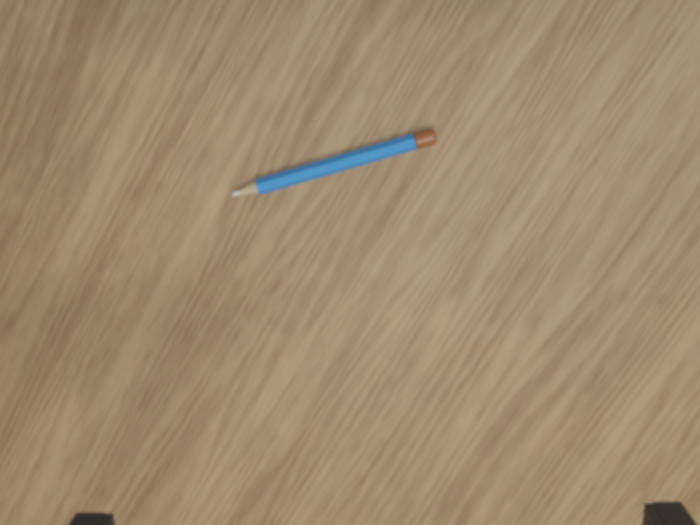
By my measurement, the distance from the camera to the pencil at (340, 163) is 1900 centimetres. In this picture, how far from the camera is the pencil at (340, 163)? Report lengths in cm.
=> 1900 centimetres can't be right. It looks like about 41.1 centimetres.
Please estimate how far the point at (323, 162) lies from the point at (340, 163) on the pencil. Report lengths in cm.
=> Approx. 0.9 centimetres
